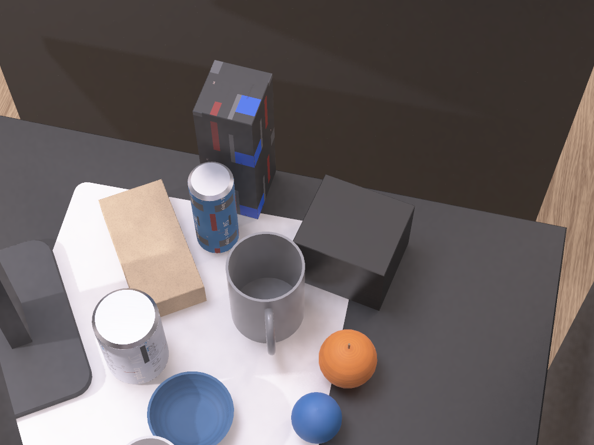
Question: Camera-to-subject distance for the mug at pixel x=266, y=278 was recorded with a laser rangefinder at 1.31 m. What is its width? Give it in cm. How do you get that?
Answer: Distance = 131.0 cm (your figure)
Edge pixels: (229, 293), (304, 293)
Size in the image = 304 - 229 = 75 px
Focal length: about 1080 px
Real size = distance * size in the image / focal length = 131.0 * 75 / 1080 = 9.1 cm
